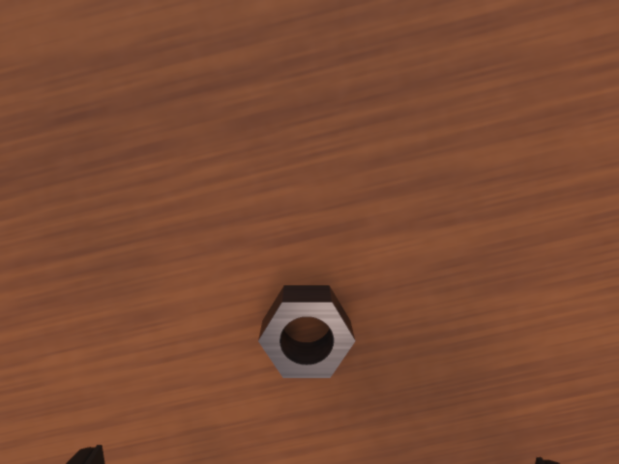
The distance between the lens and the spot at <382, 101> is 12.5 cm.
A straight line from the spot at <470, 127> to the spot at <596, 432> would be 12.4 cm long.
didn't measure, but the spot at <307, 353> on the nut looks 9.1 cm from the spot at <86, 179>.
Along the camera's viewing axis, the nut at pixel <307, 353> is 13.9 cm out.
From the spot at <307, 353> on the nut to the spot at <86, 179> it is 8.7 cm.
